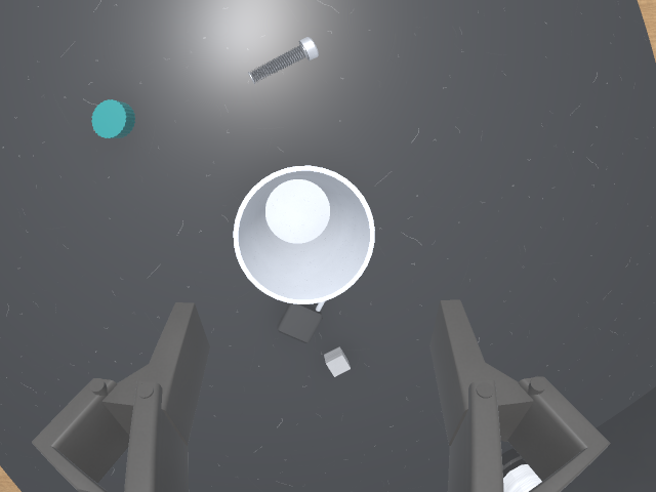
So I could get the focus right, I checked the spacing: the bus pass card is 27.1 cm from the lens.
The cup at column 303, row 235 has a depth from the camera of 35.3 cm.
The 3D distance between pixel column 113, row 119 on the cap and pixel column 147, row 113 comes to 3.2 cm.
